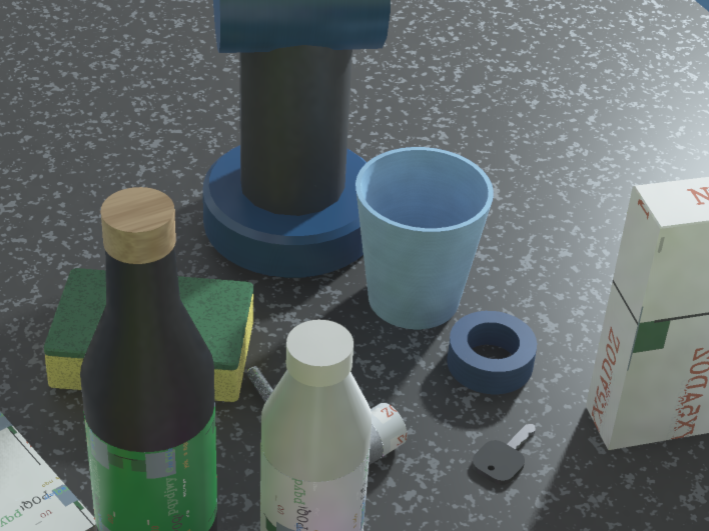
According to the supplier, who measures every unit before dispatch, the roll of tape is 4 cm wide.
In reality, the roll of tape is 4 cm wide.
